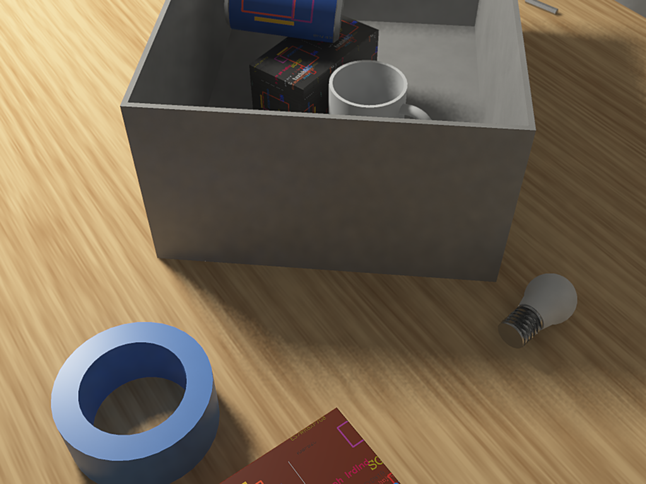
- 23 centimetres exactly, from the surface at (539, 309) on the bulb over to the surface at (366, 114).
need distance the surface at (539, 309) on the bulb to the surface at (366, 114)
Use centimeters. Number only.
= 23
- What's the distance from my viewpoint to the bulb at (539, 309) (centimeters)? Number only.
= 60
